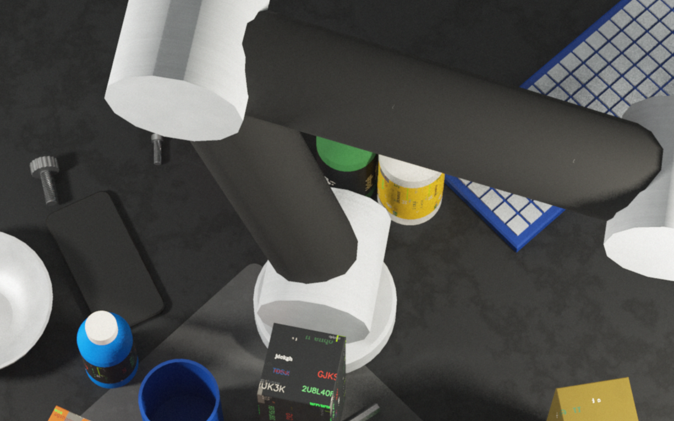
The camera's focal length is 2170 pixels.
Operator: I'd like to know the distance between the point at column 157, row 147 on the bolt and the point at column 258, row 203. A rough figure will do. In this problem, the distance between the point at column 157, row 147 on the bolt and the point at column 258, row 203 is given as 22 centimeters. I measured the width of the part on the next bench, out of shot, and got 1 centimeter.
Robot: 22 centimeters
